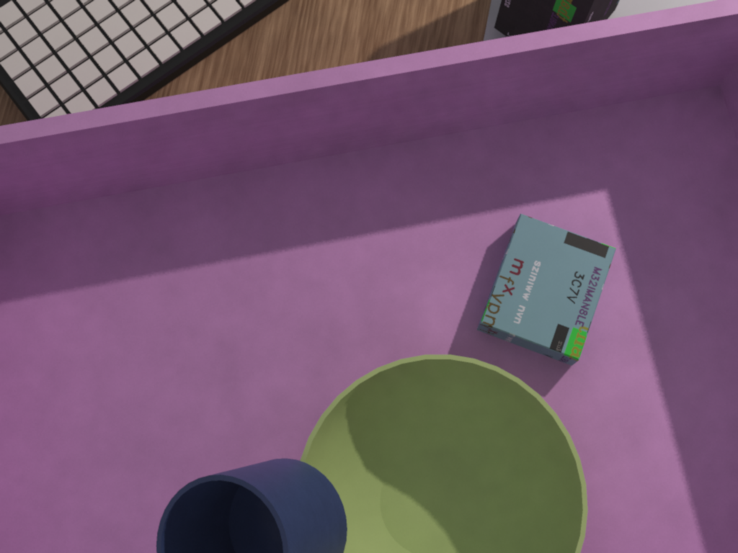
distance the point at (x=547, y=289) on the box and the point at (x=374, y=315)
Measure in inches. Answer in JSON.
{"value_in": 4.8}
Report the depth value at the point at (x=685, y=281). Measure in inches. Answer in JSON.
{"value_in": 28.1}
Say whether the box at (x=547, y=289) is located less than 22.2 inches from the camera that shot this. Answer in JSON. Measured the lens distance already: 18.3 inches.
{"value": true}
